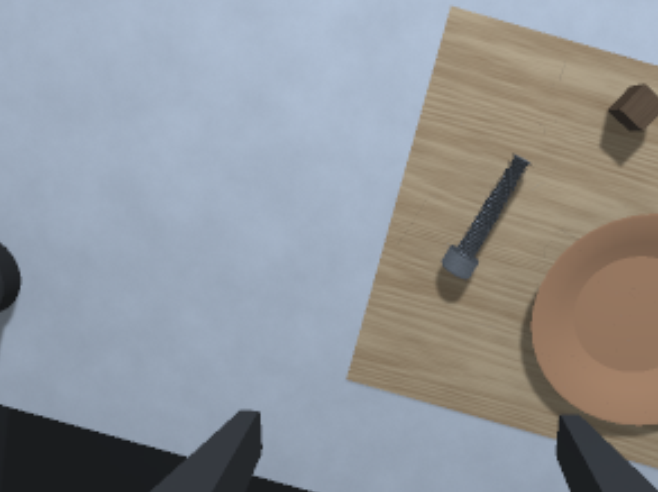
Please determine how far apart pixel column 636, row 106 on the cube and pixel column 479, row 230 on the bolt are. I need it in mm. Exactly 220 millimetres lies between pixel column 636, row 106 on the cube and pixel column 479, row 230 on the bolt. 220 millimetres
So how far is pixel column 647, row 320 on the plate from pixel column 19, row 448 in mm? 2639 millimetres
